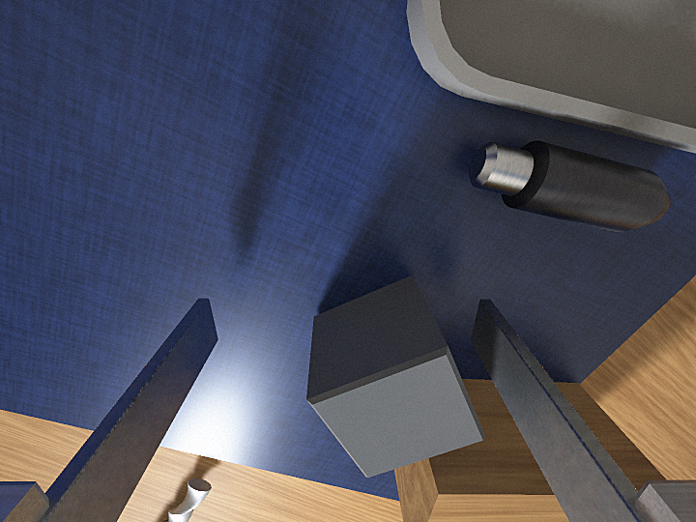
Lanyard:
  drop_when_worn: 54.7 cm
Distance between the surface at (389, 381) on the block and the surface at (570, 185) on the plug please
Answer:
Between the surface at (389, 381) on the block and the surface at (570, 185) on the plug, the distance is 6.8 cm.
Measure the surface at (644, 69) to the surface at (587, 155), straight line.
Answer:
From the surface at (644, 69) to the surface at (587, 155) it is 2.7 cm.
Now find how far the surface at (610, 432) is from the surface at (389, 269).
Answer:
In the real scene, the surface at (389, 269) and the surface at (610, 432) are separated by 10.4 cm, point to point.
